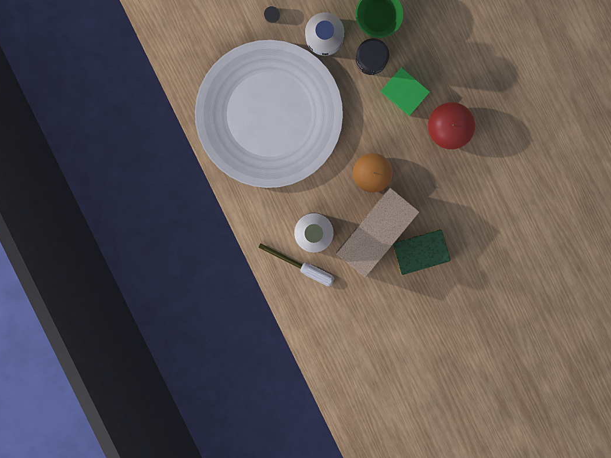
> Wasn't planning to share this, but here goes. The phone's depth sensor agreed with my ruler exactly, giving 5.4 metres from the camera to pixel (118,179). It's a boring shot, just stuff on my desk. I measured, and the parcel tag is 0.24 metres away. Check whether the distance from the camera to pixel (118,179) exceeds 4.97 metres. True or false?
True.
